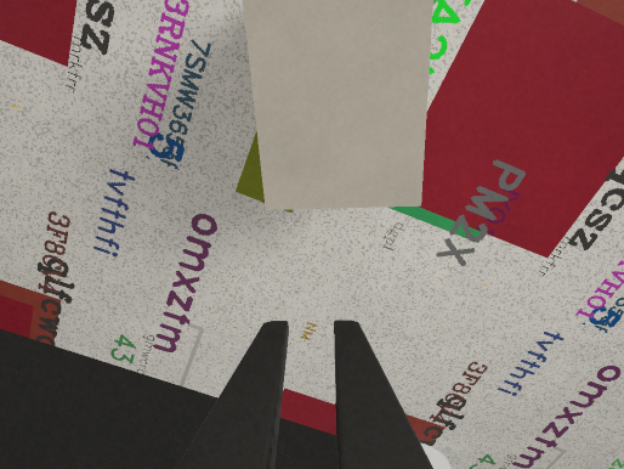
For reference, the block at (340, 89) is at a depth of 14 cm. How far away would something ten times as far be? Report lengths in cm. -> That comes to 140 centimeters.
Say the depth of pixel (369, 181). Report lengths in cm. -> That's 15.4 centimeters.
